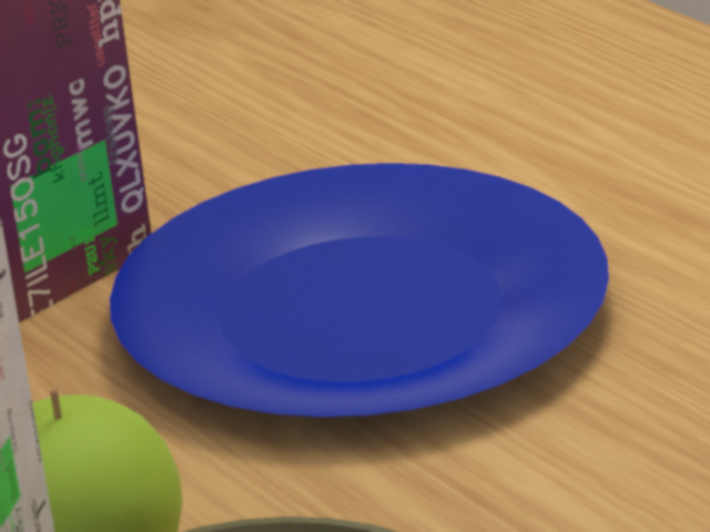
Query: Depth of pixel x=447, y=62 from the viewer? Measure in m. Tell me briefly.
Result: Approximately 1.113 m.
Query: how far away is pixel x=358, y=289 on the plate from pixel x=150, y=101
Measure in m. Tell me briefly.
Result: It comes to 0.219 m.
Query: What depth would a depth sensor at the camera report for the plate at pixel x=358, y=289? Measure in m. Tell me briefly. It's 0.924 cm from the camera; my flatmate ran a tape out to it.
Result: I think there's been a mix-up: it looks like 0.924 m, not 0.924 cm.
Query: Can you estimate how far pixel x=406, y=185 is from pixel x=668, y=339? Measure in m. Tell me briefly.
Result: I'd say 0.149 m.
